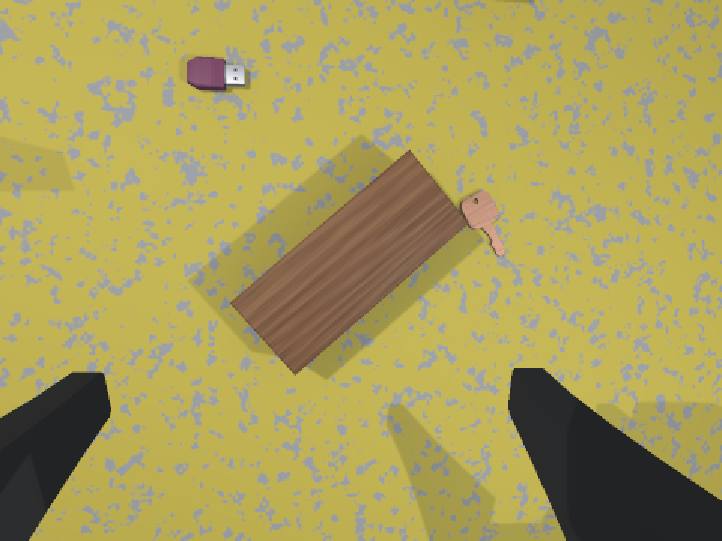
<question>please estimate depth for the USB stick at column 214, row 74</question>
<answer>278 millimetres</answer>
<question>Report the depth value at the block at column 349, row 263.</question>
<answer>263 millimetres</answer>
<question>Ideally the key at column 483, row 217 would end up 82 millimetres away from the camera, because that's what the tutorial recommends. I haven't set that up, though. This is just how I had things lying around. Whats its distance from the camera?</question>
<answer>311 millimetres</answer>
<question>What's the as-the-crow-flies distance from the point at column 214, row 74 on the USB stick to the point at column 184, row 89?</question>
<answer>23 millimetres</answer>
